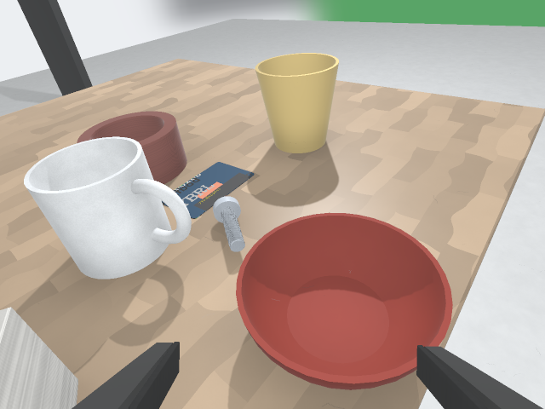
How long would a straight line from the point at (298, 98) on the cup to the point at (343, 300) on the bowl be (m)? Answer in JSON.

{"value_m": 0.203}

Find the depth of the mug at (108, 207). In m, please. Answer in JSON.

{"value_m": 0.217}

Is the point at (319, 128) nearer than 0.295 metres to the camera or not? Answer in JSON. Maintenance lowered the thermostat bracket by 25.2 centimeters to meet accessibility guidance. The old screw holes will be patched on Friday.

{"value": false}

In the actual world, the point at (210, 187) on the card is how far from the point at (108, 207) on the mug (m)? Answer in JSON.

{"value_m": 0.128}

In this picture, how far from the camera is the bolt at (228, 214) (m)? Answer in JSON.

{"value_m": 0.271}

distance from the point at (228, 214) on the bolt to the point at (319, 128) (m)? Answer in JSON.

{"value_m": 0.153}

